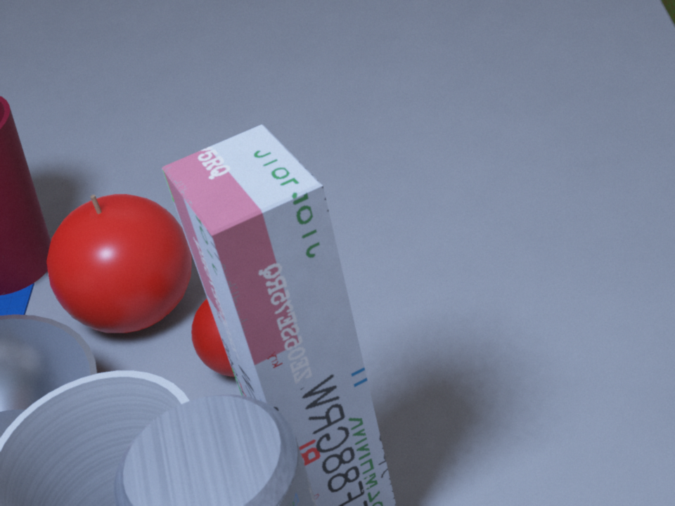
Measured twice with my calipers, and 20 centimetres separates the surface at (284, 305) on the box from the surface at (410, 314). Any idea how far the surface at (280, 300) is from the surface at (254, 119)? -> 38.4 centimetres
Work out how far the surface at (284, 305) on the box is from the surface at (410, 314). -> 20 centimetres
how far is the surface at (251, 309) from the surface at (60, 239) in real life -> 22.4 centimetres
